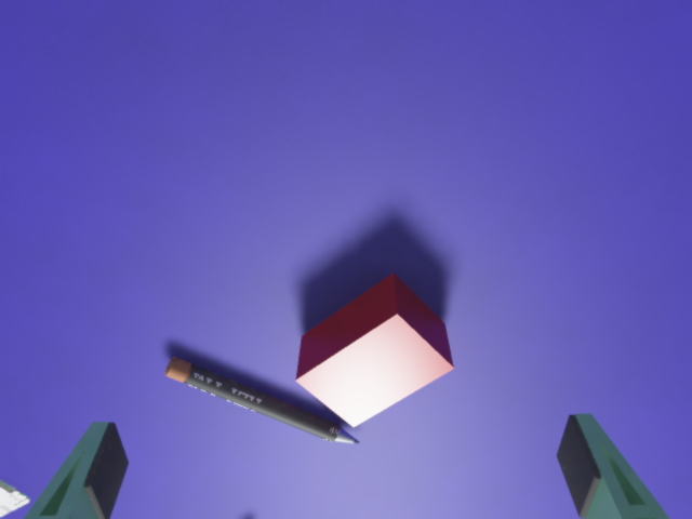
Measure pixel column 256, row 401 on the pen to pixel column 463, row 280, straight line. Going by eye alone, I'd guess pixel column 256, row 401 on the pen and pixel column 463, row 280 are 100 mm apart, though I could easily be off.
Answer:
95 mm
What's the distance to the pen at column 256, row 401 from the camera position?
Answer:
231 mm
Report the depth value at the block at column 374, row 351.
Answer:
193 mm
